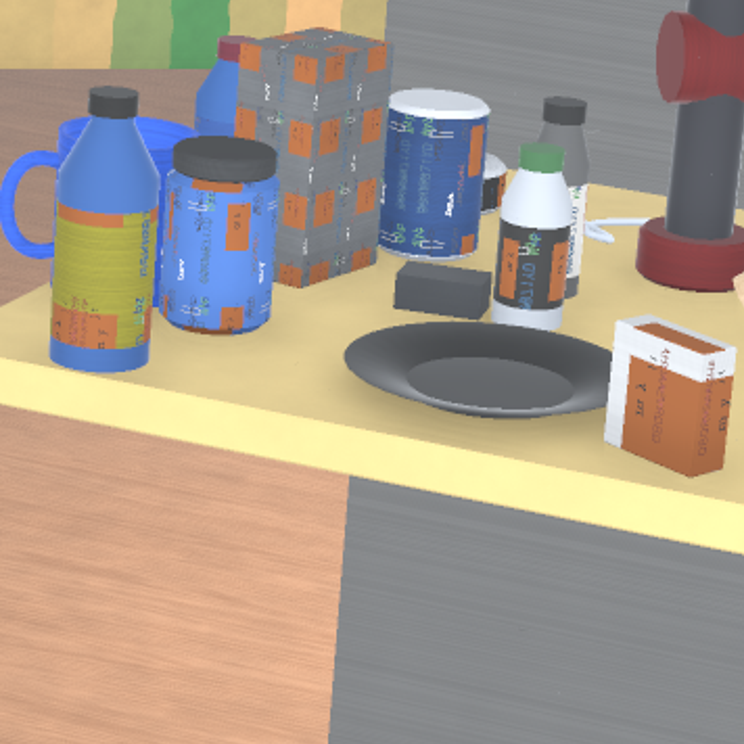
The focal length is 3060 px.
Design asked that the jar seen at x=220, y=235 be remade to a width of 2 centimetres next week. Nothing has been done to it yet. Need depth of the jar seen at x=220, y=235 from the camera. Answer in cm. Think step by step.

Physical size ~ 7.1 cm
Edges: (163, 231), (275, 239)
Size in the image = sqrt((275 - 163)**2 + (239 - 231)**2) = 112 px
Distance = focal length * physical size / size in the image = 3060 * 7.1 / 112 = 194.0 cm
